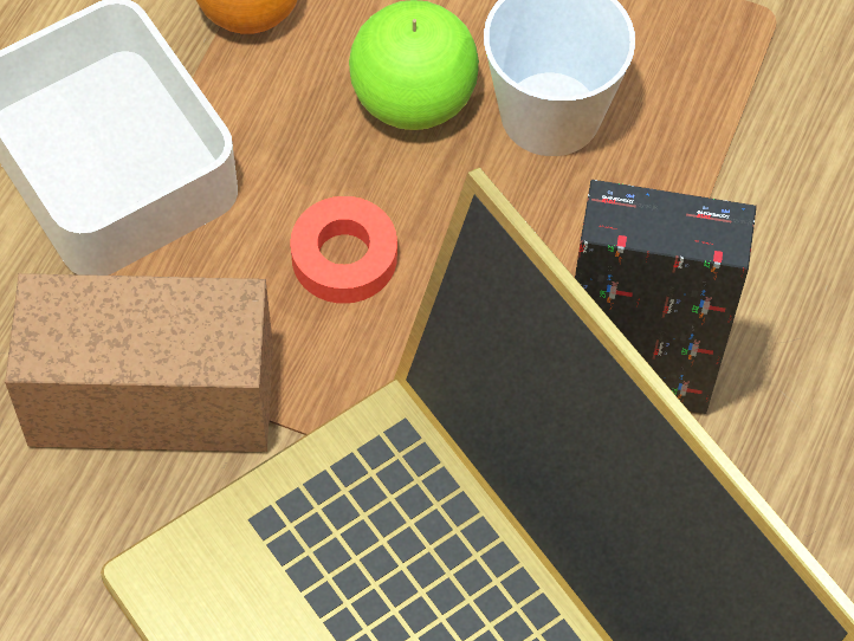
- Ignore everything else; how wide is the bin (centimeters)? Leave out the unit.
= 12.6
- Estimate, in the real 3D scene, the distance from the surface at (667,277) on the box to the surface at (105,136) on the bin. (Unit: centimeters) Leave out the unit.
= 40.7
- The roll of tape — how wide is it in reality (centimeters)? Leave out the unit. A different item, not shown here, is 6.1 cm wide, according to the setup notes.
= 6.4
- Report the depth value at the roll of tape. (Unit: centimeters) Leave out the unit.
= 133.1
